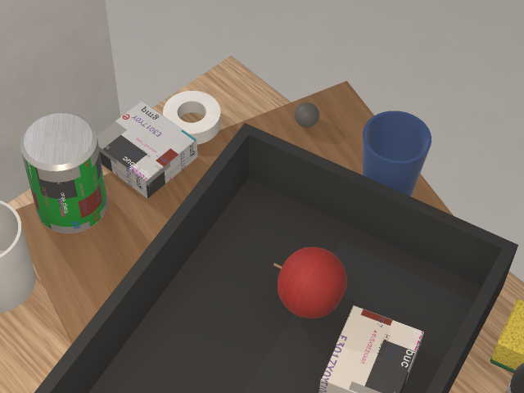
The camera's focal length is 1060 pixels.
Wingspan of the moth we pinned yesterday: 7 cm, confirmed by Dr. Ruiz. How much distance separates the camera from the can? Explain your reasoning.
True size: about 12.5 cm
Edge pixels: (51, 114), (81, 230)
Apparent size = sqrt((81 - 51)^2 + (230 - 114)^2) = 120 px
Depth = focal length * true size / apparent size = 1060 * 12.5 / 120 = 110.4 cm
